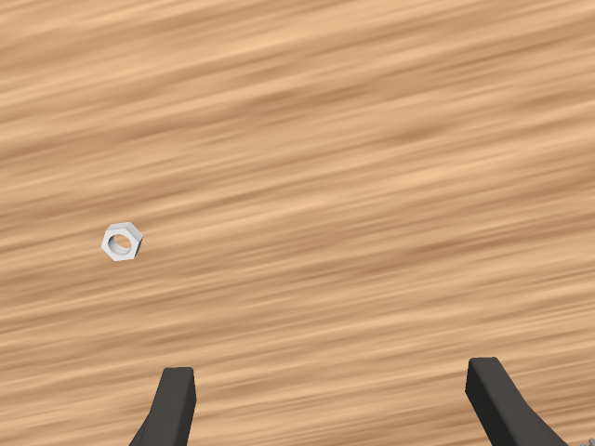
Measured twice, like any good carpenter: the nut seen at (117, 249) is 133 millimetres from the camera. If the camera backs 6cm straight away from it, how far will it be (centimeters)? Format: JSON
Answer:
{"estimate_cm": 19.3}
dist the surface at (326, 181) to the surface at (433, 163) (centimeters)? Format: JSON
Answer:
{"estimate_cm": 2.6}
